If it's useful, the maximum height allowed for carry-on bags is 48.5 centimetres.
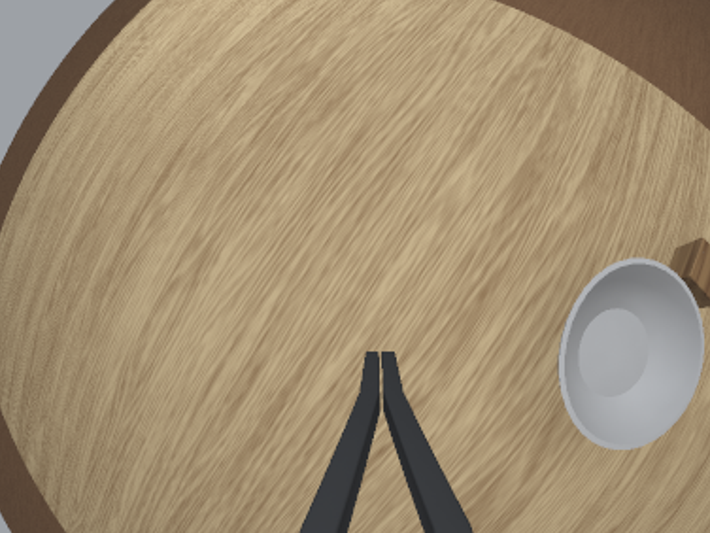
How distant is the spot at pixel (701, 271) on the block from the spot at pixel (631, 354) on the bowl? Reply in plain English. 6.7 centimetres or so.
